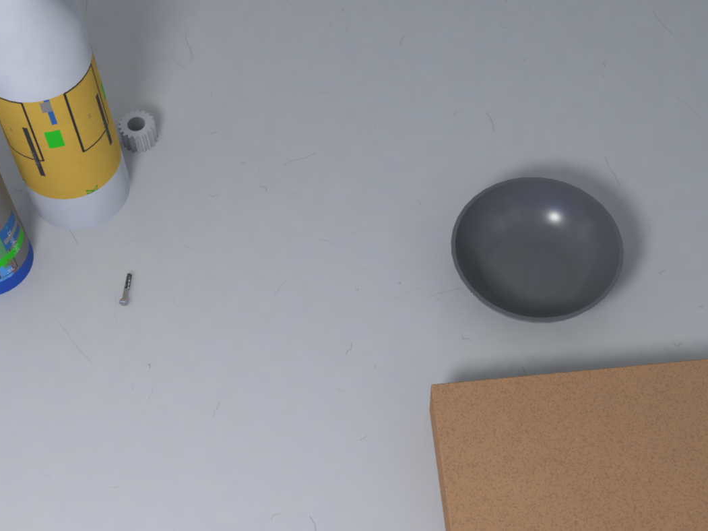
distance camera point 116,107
1.025 metres.
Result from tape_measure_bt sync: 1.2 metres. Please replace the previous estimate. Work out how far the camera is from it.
1.2 metres.
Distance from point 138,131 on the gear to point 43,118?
0.167 metres.
